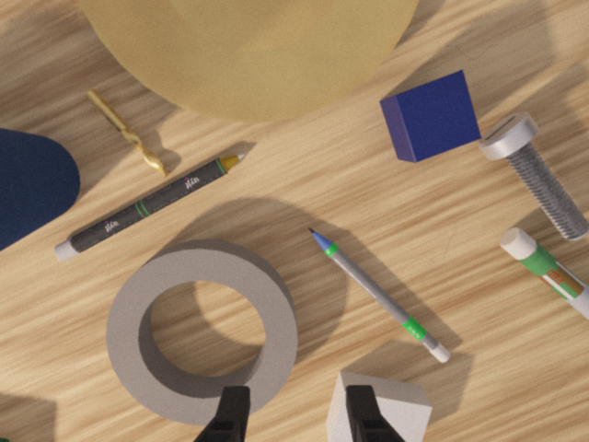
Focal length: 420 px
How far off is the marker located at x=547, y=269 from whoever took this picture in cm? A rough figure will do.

26 cm

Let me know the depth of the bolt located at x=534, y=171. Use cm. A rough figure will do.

24 cm

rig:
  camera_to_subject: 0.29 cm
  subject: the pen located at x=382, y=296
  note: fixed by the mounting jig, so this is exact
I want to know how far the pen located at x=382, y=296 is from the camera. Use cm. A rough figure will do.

That 0.29 cm doesn't fit this picture. I'd estimate 27 cm.

